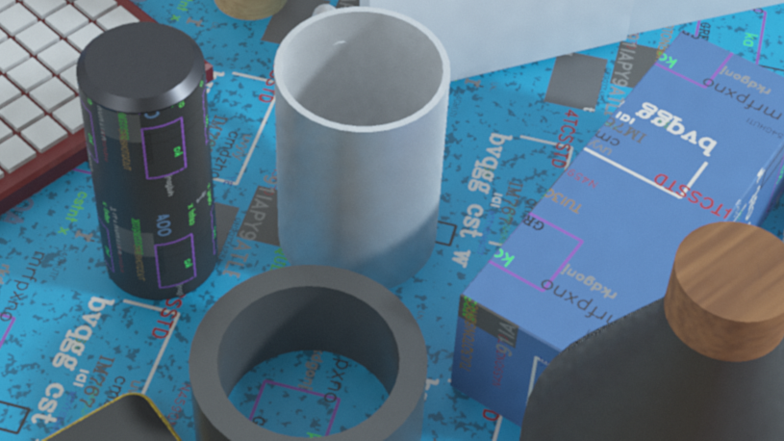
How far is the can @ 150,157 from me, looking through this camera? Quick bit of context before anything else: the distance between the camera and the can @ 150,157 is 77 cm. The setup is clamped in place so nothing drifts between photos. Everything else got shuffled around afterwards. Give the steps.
Distance ≈ 77.0 cm (as stated)
Answer: 77.0 cm
